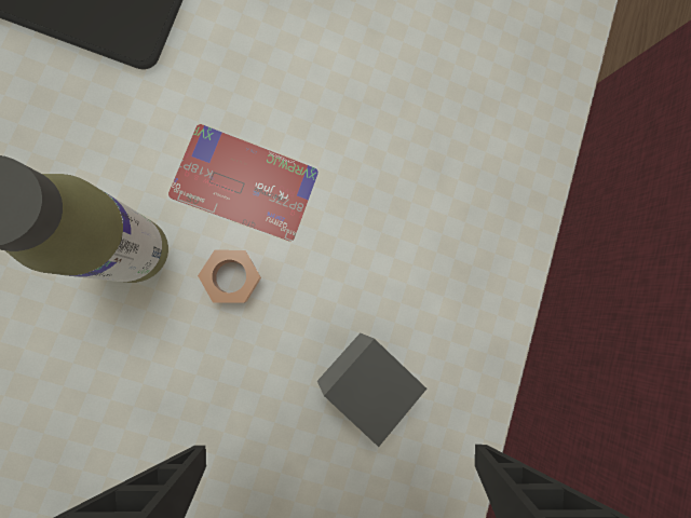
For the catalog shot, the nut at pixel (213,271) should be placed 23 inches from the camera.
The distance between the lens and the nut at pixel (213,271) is 9.8 inches.
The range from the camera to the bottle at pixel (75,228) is 6.1 inches.
